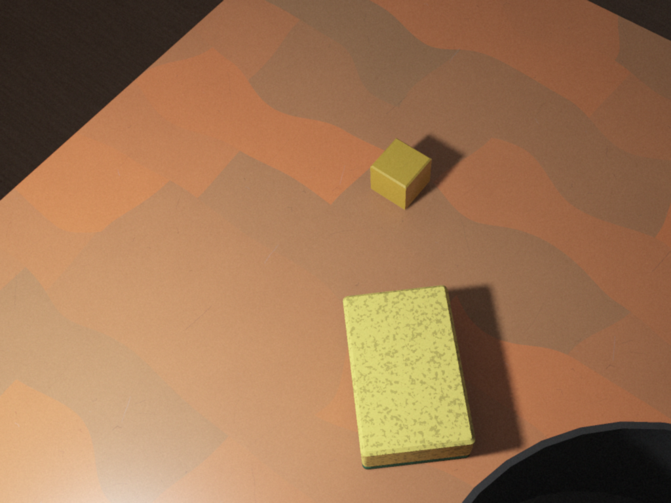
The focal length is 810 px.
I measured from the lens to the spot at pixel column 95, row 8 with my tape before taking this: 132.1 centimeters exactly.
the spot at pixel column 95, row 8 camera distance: 132.1 centimeters
